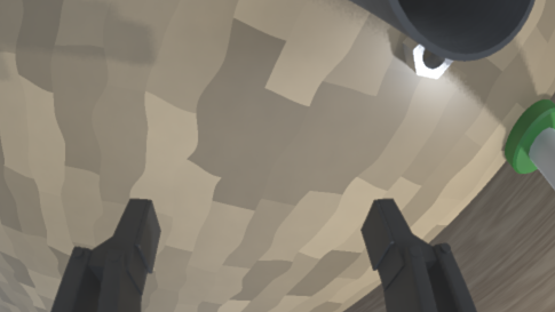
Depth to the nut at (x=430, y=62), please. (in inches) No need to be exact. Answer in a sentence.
The depth of the nut at (x=430, y=62) is 8 inches.

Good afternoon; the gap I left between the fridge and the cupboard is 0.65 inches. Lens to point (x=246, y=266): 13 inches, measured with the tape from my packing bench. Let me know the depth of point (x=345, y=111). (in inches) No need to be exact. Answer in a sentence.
Relative to the camera, point (x=345, y=111) sits at a depth of 8 inches.

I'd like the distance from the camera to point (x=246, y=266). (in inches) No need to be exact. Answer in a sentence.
Point (x=246, y=266) has a depth from the camera of 13 inches.

